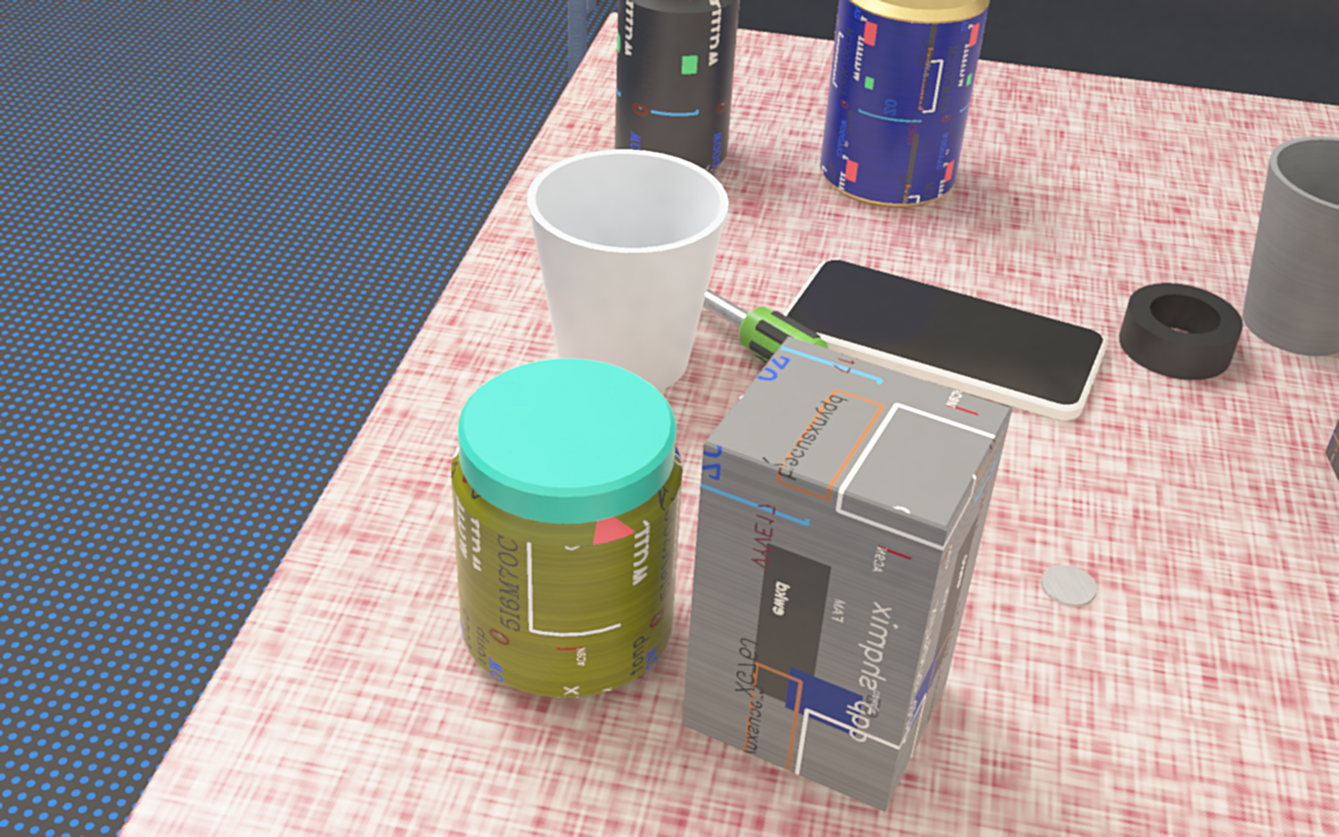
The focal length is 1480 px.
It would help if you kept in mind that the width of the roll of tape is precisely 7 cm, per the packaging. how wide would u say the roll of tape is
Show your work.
Actual size = 7.0 cm, as given
No estimate is needed, so the answer is 7.0 cm.
